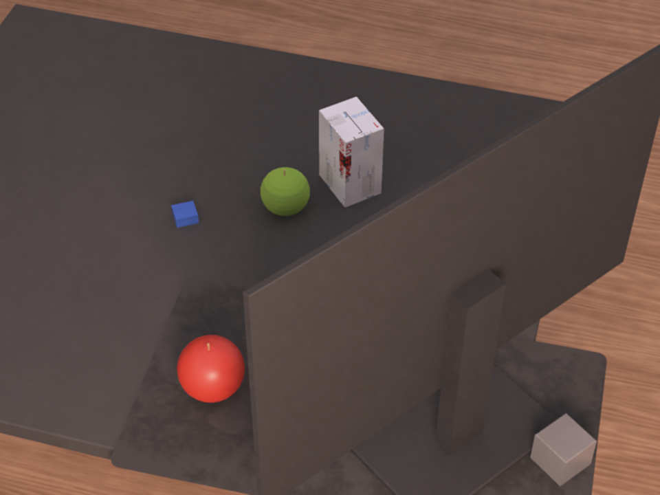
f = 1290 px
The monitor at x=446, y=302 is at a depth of 4.4 ft.
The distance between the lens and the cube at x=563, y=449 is 4.9 ft.
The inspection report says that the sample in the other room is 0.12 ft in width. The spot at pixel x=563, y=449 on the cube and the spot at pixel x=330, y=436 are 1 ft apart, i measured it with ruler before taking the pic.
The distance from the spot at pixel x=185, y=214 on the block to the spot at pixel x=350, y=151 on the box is 0.8 ft.
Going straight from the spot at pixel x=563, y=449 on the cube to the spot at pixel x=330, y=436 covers 1 ft.
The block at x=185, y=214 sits 6 ft from the camera.
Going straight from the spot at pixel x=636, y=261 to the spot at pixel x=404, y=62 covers 2.6 ft.
